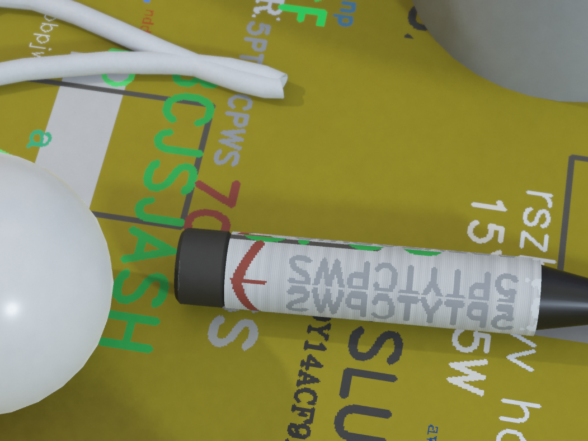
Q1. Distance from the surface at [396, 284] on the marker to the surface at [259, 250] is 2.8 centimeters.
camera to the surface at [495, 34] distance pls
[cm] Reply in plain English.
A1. It's 31.7 centimeters away.

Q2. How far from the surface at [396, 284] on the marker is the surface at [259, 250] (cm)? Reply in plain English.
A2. Straight line: 2.8 centimeters.

